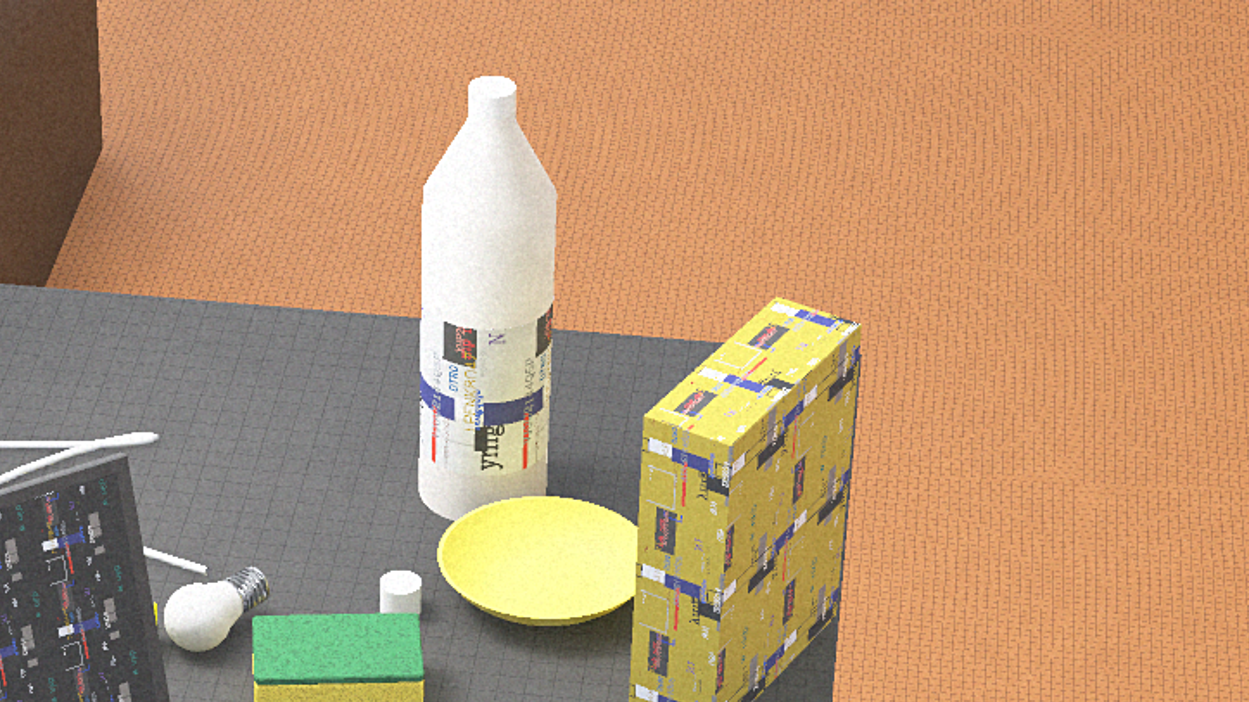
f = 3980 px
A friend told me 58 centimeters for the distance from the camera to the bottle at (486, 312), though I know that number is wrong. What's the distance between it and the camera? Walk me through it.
Physical size ≈ 8.6 cm
Edge pixels: (423, 297), (552, 299)
Apparent size = √((552 − 423)² + (299 − 297)²) = 129 px
Distance = focal length × physical size ÷ apparent size = 3980 × 8.6 ÷ 129 = 265.3 cm
